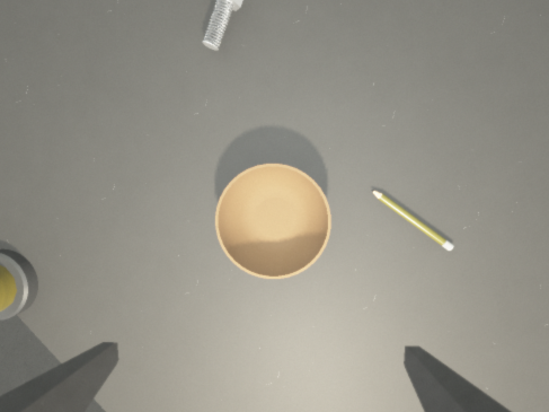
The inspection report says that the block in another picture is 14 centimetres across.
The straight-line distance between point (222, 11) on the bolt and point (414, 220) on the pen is 32.8 centimetres.
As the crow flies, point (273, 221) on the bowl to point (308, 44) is 21.6 centimetres.
